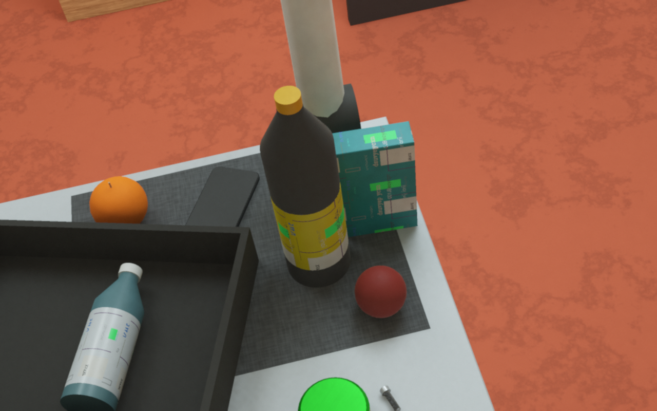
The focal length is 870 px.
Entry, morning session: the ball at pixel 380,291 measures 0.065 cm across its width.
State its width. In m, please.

Roughly 0.065 m. The 0.065 cm figure must have the wrong number or unit.

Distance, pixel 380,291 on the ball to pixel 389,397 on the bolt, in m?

0.129 m

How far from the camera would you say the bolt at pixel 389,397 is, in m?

1.04 m

